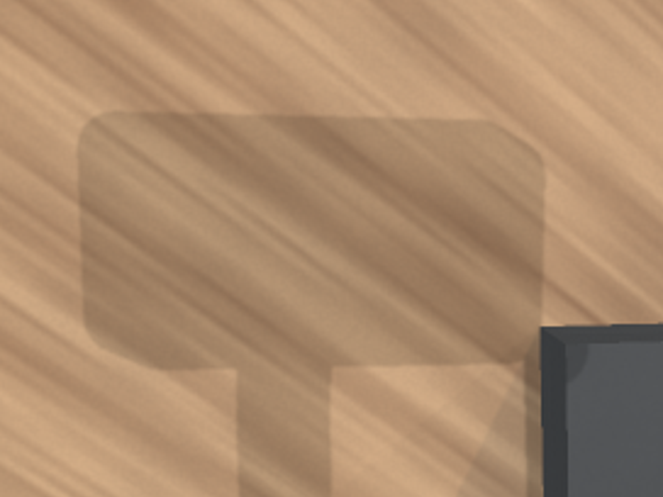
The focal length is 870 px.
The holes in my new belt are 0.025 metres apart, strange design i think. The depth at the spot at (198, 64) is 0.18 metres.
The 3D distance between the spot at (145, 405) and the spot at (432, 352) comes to 0.055 metres.
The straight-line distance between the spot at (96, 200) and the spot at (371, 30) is 0.06 metres.
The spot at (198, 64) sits 0.18 metres from the camera.
